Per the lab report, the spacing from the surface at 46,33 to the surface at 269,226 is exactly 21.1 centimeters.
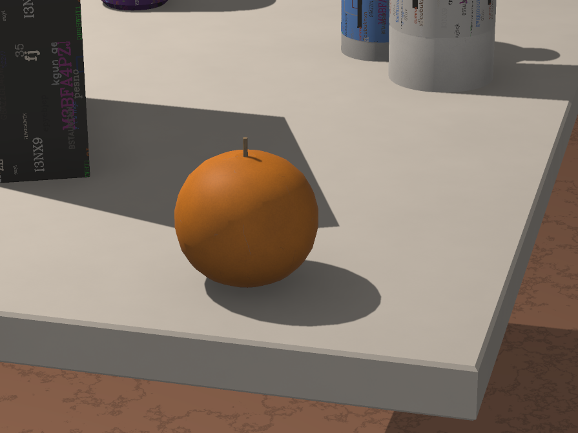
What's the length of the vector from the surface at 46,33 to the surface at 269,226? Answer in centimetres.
21.1
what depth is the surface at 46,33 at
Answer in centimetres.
91.9
